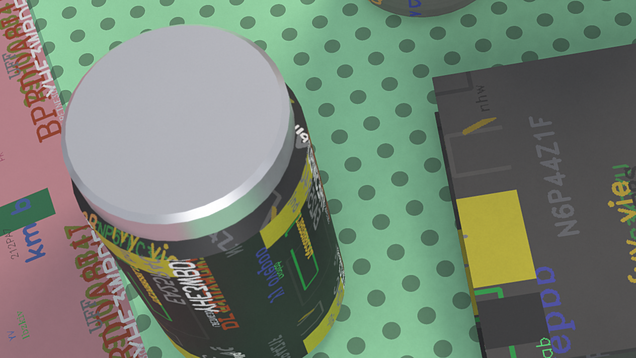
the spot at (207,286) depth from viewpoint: 35 centimeters
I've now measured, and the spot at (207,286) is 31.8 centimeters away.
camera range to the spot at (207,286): 31.8 centimeters
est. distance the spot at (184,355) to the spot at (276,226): 10 centimeters
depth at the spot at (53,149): 125.7 centimeters
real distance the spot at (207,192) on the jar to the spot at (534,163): 14.2 centimeters
